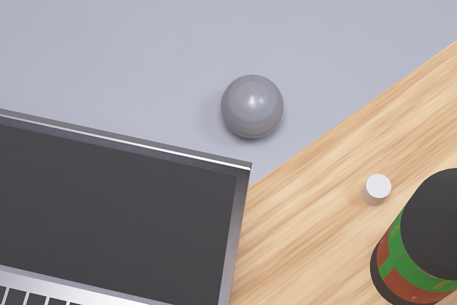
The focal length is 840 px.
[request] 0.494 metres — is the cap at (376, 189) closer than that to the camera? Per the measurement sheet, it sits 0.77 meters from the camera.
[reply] No.
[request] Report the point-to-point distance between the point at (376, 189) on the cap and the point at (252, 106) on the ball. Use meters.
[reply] 0.138
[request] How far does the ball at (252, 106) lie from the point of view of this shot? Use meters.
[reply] 0.767
